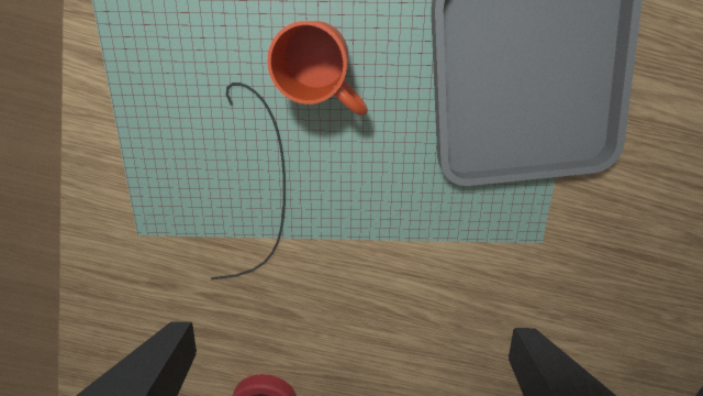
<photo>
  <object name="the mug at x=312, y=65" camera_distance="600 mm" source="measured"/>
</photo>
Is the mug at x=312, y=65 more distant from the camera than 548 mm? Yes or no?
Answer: Yes.
